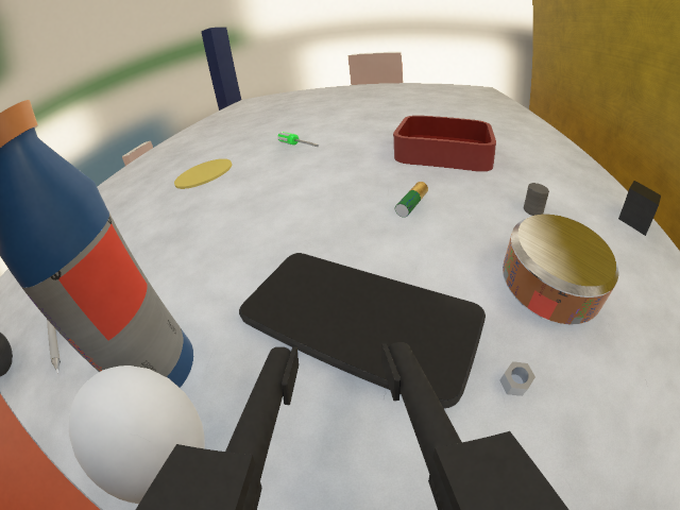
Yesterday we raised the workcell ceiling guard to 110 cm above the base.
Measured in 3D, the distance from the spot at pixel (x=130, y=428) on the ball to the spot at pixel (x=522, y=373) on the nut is 18 cm.
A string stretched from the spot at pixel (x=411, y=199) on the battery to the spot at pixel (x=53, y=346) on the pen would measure 35 cm.
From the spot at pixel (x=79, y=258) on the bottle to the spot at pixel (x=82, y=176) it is 4 cm.
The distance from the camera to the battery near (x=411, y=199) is 26 cm.
